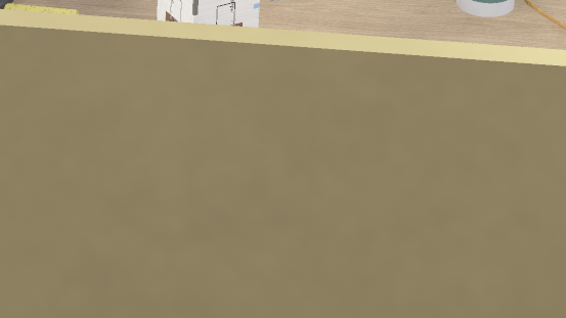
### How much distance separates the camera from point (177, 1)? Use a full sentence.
Relative to the camera, point (177, 1) sits at a depth of 8.3 ft.

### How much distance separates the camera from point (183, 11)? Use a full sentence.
The depth of point (183, 11) is 8.3 ft.

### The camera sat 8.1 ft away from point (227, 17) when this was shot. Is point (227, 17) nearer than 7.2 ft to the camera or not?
Nope.

